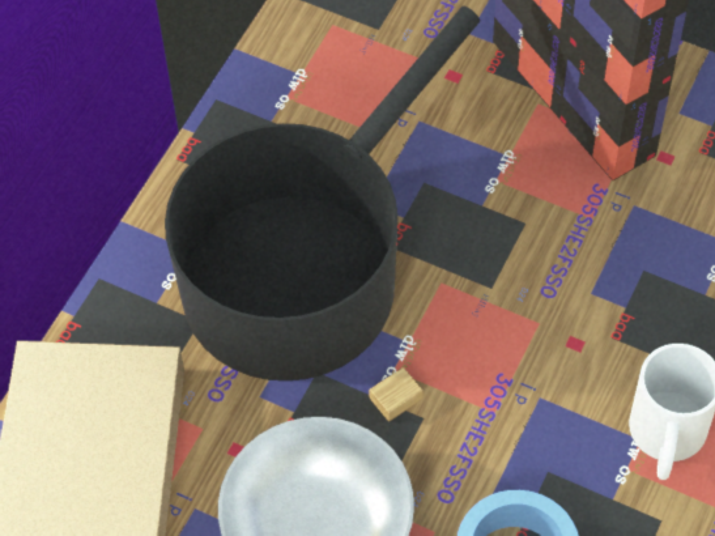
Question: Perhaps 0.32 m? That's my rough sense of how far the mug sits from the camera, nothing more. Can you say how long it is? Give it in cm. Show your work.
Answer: Distance ~ 159.3 cm
Edge pixels: (656, 458), (692, 346)
Apparent size = sqrt((692 - 656)**2 + (458 - 346)**2) = 118 px
Focal length ~ 1870 px
True size = distance * apparent size / focal length = 159.3 * 118 / 1870 = 10.1 cm
